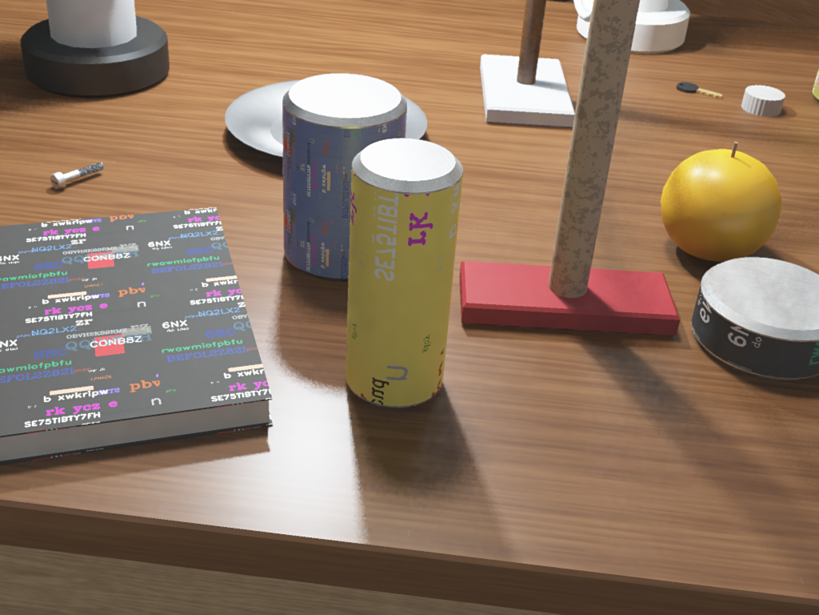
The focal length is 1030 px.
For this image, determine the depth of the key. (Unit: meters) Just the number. 0.944
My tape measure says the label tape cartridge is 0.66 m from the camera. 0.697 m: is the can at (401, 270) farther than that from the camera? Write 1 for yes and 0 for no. 0
